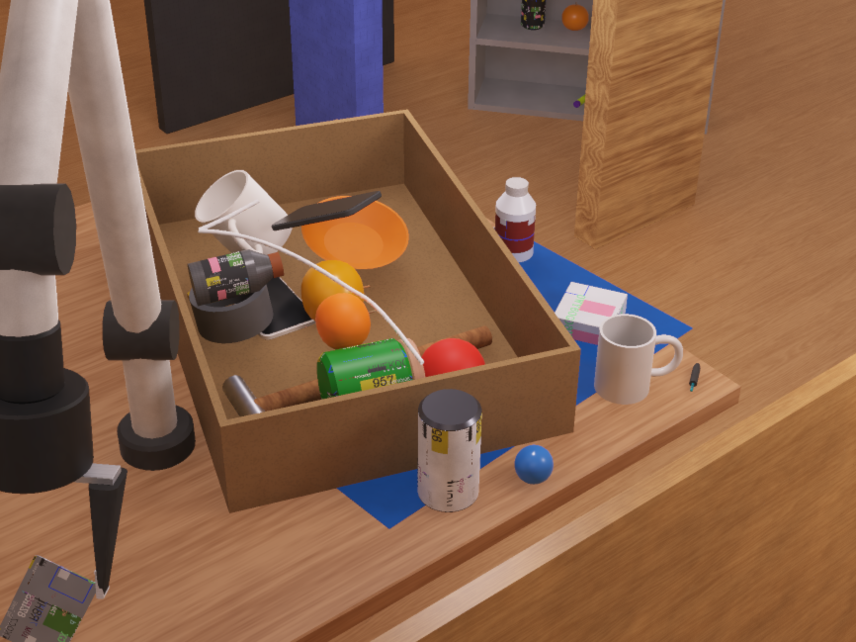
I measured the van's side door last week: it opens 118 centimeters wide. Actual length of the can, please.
13 centimeters
